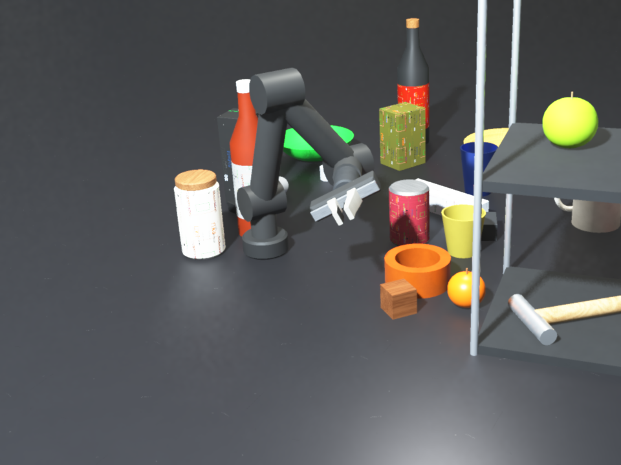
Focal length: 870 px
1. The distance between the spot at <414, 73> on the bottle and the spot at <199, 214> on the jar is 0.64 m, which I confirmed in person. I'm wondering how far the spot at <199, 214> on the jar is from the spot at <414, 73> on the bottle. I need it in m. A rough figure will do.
0.64
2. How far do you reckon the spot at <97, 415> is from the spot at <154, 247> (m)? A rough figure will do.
0.46
